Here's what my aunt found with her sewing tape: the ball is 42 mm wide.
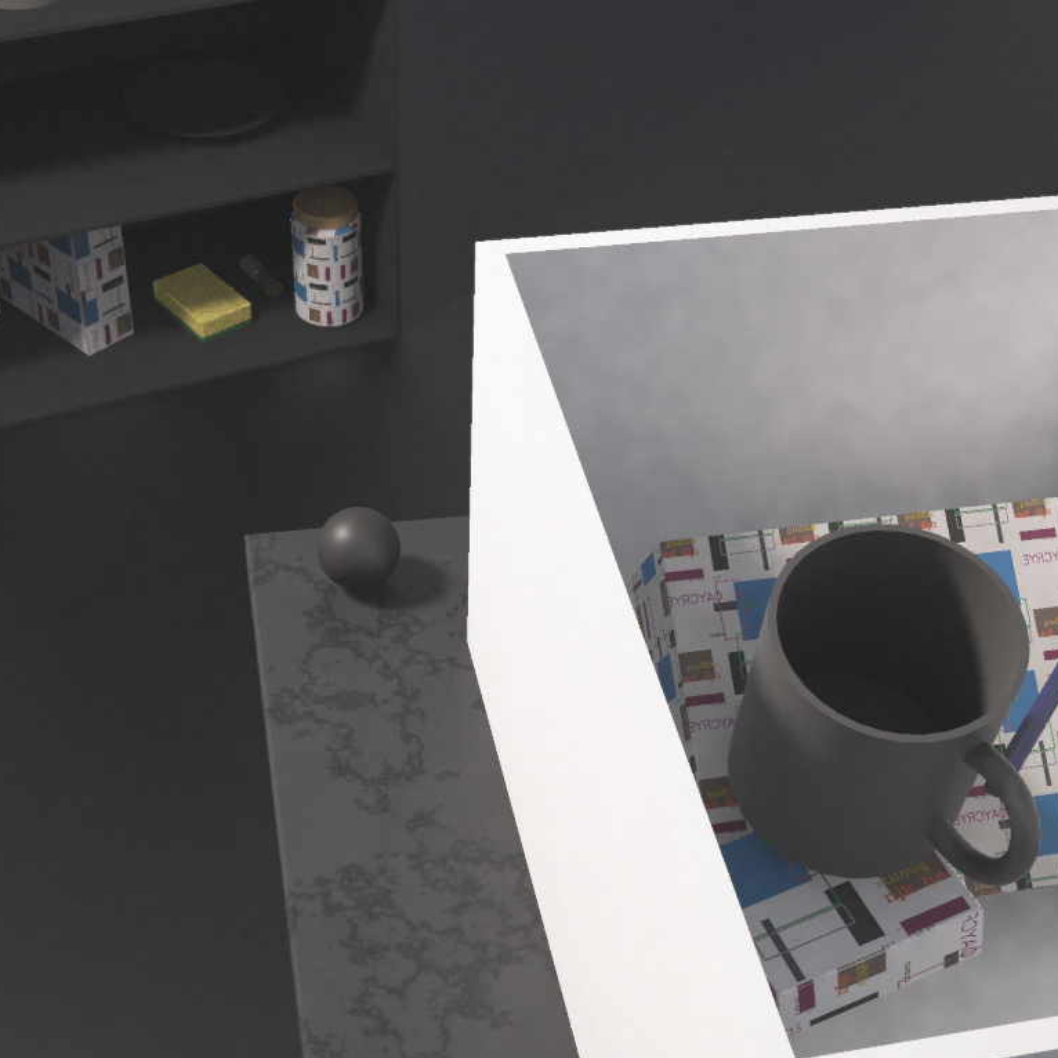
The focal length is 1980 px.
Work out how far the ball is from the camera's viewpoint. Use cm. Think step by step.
True size ≈ 4.2 cm, as given
Opposite edges: (316, 548), (399, 548)
Size in pixels = 399 − 316 = 83 px
Distance = focal length × true size ÷ size in pixels = 1980 × 4.2 ÷ 83 = 100.2 cm
